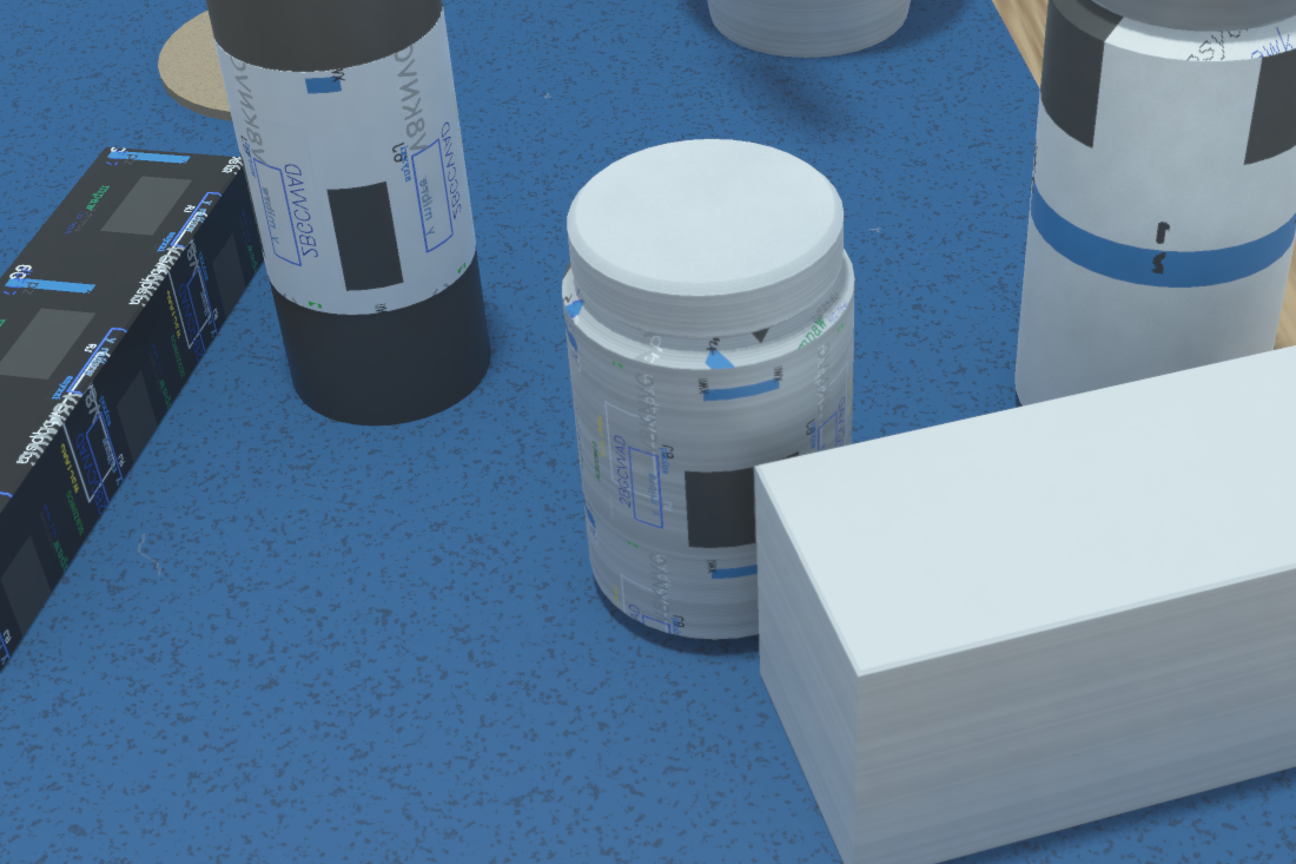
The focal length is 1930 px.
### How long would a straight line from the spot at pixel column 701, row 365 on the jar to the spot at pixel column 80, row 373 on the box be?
195 mm

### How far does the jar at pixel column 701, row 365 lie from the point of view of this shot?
426 mm

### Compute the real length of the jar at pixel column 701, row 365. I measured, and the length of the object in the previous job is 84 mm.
122 mm

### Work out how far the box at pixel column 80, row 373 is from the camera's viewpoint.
523 mm

